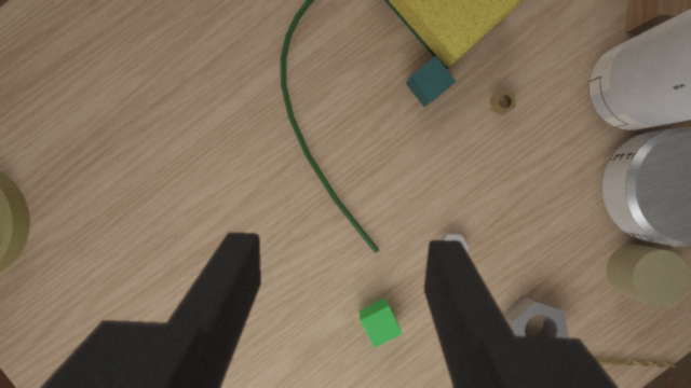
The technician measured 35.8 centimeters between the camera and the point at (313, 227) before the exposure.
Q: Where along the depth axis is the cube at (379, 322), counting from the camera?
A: 33.5 centimeters.
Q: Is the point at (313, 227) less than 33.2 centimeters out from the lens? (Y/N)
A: N.
